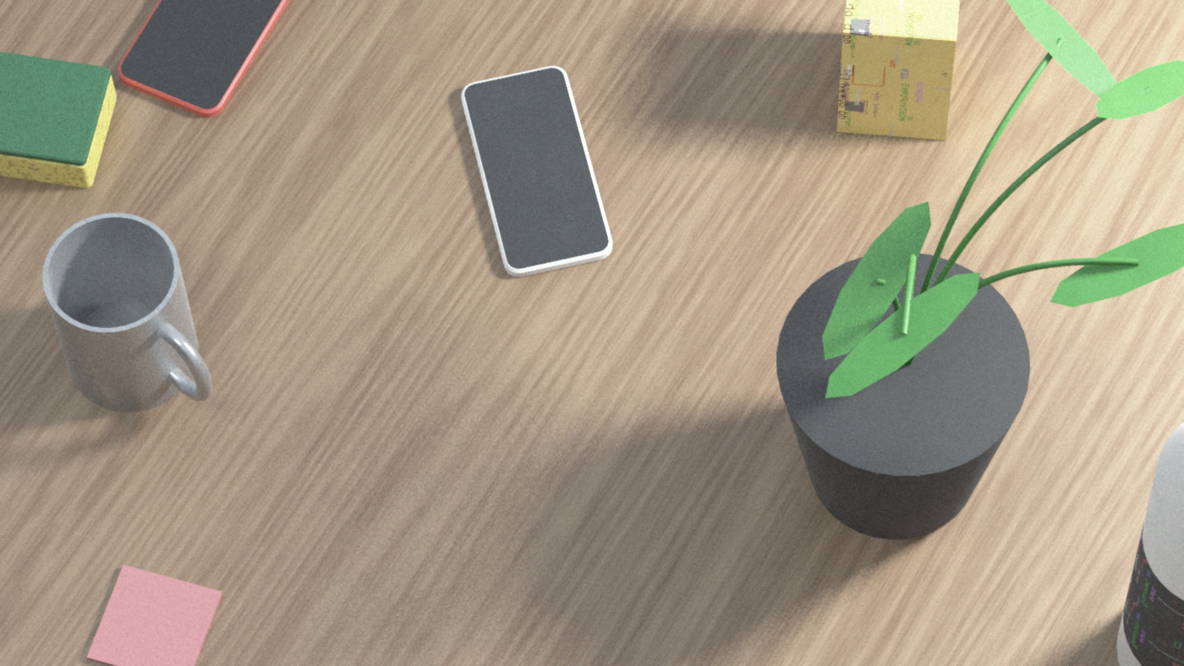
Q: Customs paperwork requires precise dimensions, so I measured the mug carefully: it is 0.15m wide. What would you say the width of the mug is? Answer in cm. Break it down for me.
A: True span = 15.0 cm, as given
So the width is 15.0 cm.
